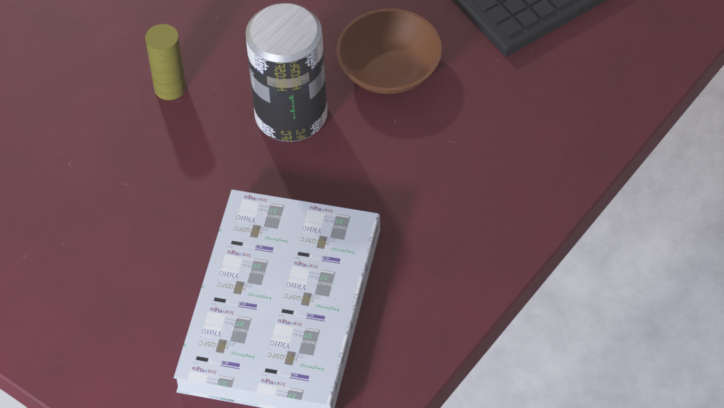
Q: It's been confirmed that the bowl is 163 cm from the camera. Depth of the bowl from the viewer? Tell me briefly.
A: 163 cm.
